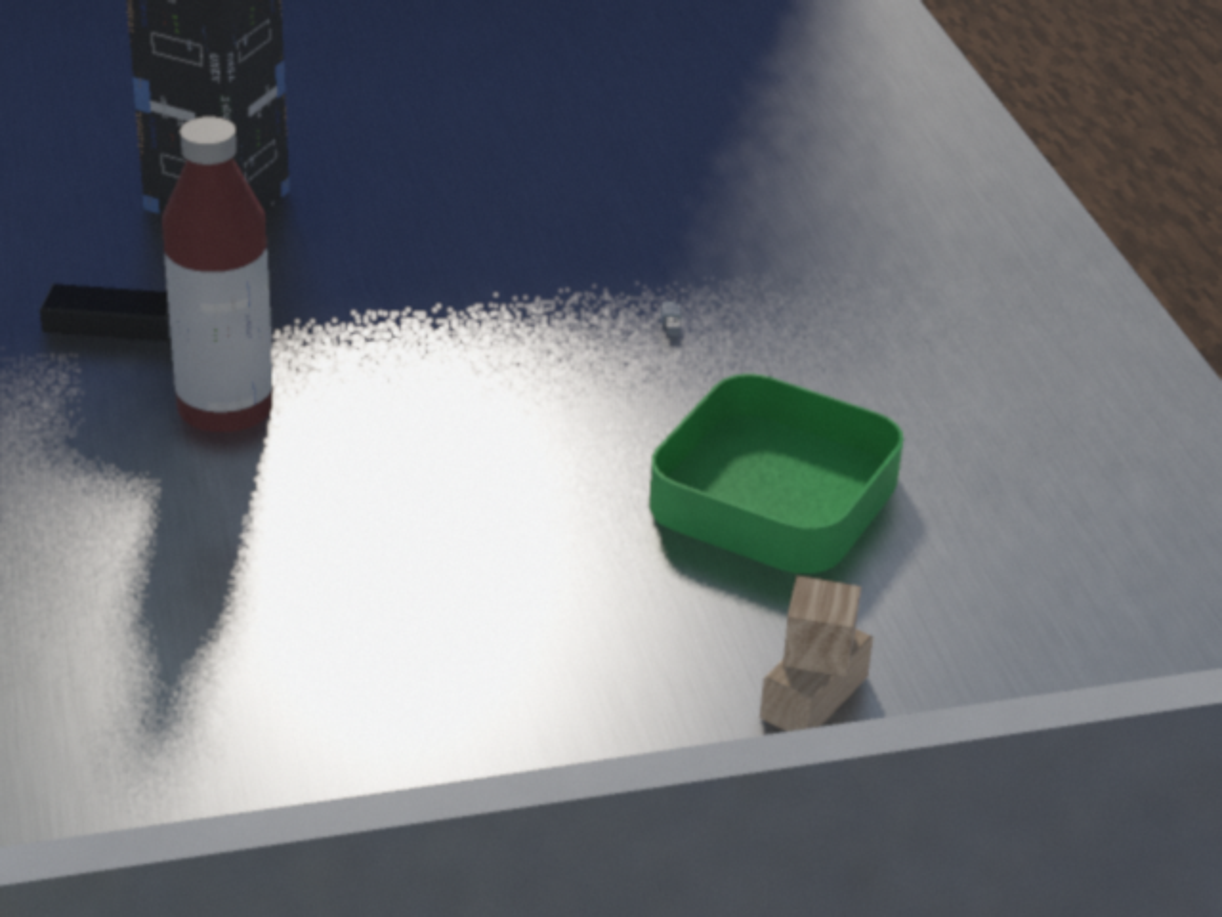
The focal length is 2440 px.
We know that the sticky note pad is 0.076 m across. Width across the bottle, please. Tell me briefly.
In reality, the bottle is 0.06 m wide.
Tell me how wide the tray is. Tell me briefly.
The width of the tray is 0.13 m.
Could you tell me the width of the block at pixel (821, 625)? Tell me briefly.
The true width of the block at pixel (821, 625) is 0.03 m.
